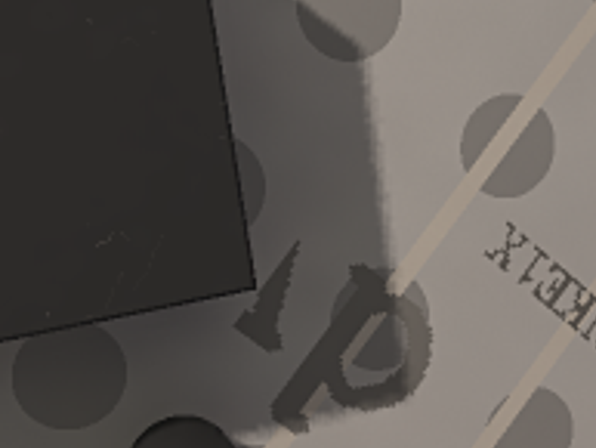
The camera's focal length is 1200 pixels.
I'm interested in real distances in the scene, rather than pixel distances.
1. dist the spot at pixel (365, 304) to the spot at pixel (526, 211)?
The 3D distance between the spot at pixel (365, 304) and the spot at pixel (526, 211) comes to 3.4 centimetres.
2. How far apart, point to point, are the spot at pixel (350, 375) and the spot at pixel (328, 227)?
Measured point to point, the spot at pixel (350, 375) and the spot at pixel (328, 227) are 2.7 centimetres apart.
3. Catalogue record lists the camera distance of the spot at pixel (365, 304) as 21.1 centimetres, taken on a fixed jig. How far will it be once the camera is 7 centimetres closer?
Going by the figure you gave, it's 14.1 centimetres.
